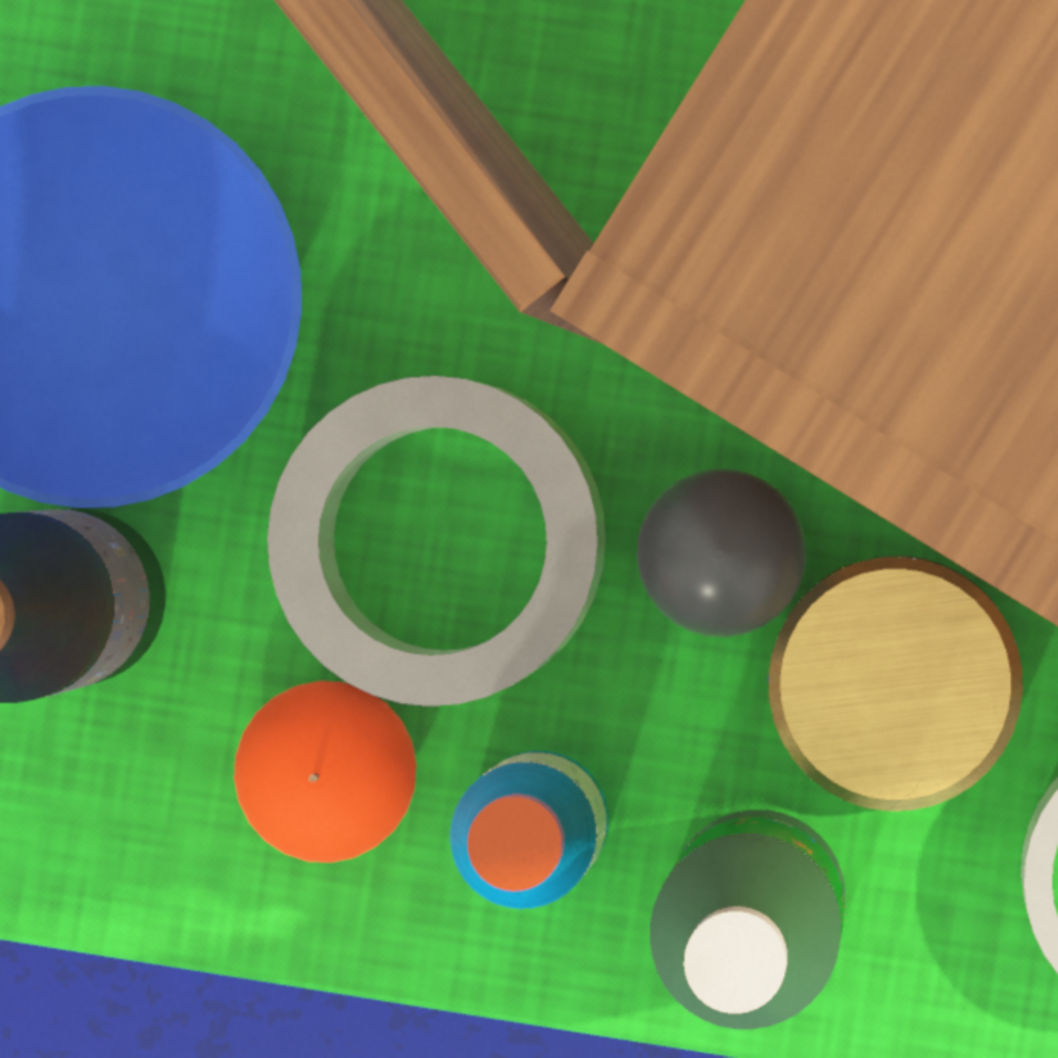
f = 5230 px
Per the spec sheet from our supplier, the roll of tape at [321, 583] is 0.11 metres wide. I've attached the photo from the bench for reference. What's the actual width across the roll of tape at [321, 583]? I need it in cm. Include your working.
Physical size ≈ 11.0 cm (from the question)
So the width is 11.0 cm.
